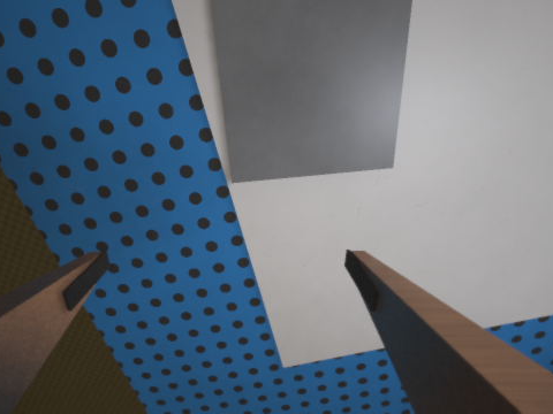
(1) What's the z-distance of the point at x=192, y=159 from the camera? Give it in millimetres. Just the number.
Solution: 176
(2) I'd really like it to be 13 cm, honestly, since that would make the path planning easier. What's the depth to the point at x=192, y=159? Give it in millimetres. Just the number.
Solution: 176
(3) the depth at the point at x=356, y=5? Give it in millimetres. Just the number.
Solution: 153
